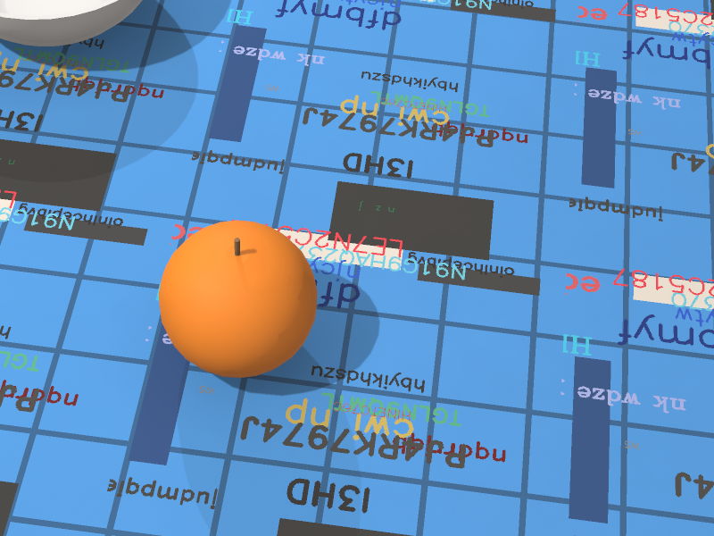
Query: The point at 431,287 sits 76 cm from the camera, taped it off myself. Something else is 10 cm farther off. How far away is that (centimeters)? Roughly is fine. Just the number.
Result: 86
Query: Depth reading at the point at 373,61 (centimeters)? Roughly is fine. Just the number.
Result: 86
